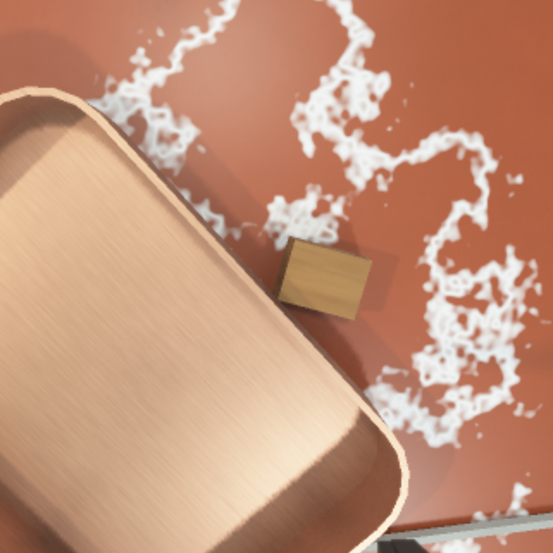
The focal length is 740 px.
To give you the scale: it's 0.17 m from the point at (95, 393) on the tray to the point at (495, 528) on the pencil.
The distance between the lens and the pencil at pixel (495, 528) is 0.3 m.
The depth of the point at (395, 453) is 0.26 m.
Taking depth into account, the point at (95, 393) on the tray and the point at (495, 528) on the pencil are 0.17 m apart.
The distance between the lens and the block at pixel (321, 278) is 0.27 m.
